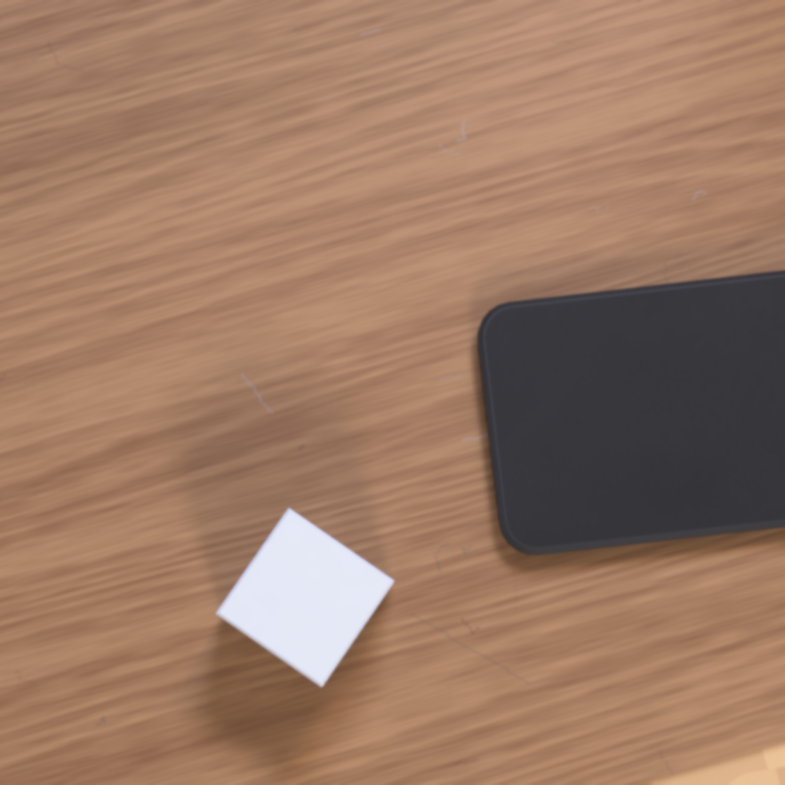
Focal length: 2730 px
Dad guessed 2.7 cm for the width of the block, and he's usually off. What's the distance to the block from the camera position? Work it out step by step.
Real span ≈ 3.4 cm
Opposite edges: (252, 560), (357, 633)
Span in the image = √((357 − 252)² + (633 − 560)²) = 128 px
Distance = focal length × real span / span in the image = 2730 × 3.4 / 128 = 72.5 cm
